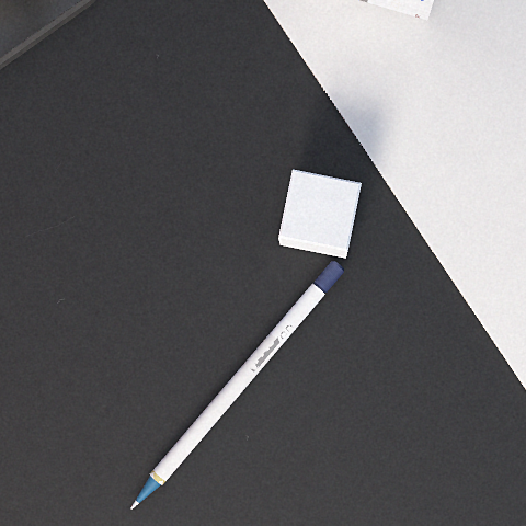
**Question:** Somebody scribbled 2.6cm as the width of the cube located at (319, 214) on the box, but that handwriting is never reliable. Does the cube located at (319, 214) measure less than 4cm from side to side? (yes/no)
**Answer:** Yes

